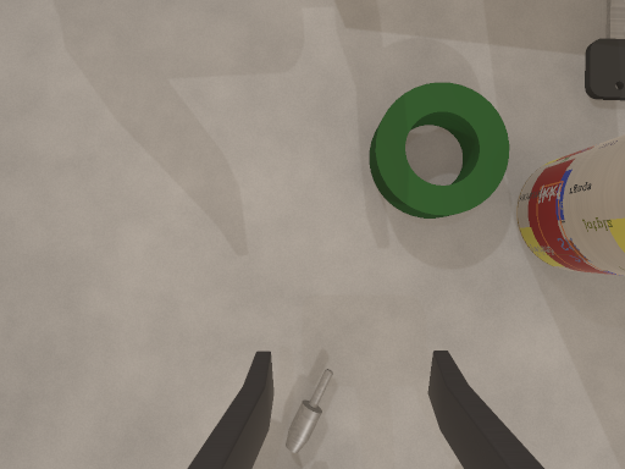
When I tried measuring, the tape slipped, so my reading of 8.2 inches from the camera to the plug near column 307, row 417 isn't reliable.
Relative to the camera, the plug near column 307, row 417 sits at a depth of 7 inches.
